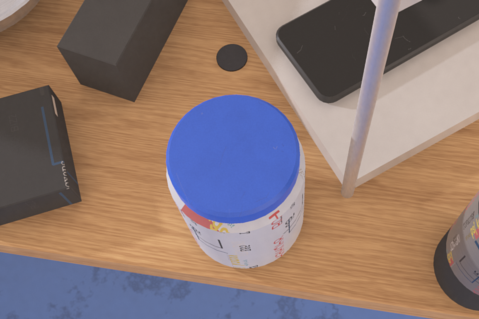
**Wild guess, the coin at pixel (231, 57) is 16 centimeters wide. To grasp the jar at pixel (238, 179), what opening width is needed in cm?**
7.6

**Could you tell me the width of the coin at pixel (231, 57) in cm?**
2.4

